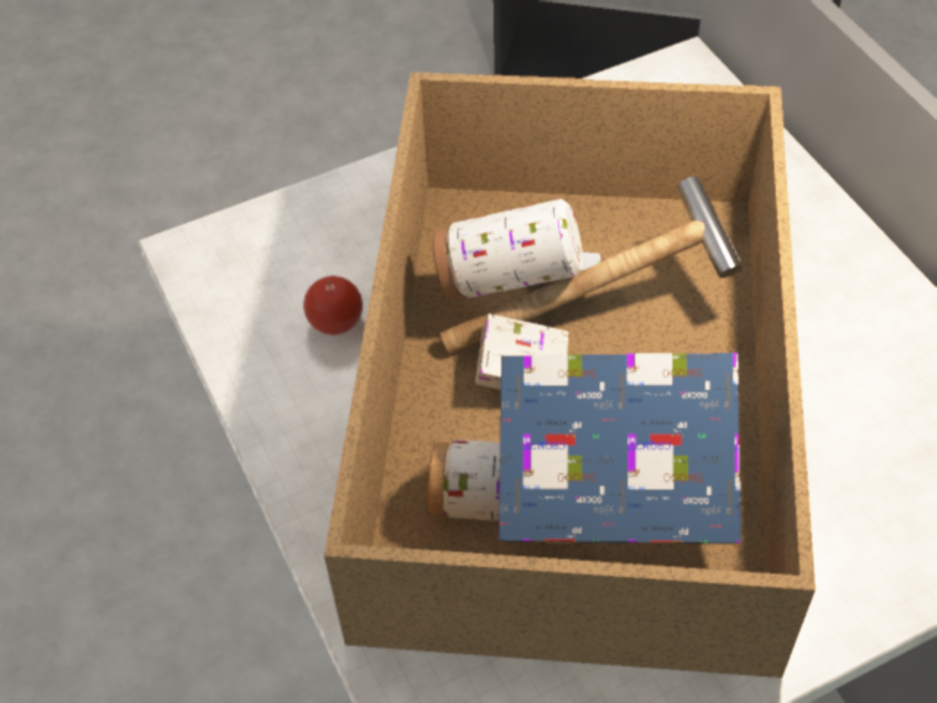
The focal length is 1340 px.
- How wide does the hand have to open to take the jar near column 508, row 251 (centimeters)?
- 7.7 cm
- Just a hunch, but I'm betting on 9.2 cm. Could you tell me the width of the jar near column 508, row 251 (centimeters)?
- 7.7 cm
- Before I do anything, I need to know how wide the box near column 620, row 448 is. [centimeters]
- 21 cm
